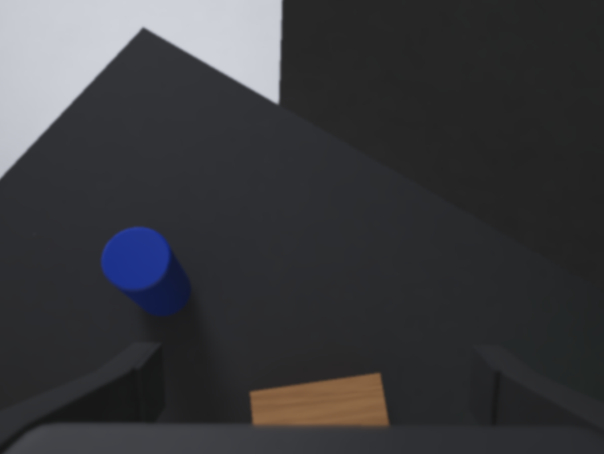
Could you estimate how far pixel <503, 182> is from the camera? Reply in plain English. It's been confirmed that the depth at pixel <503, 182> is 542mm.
The depth of pixel <503, 182> is 542mm.

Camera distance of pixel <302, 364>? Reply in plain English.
The depth at pixel <302, 364> is 246mm.

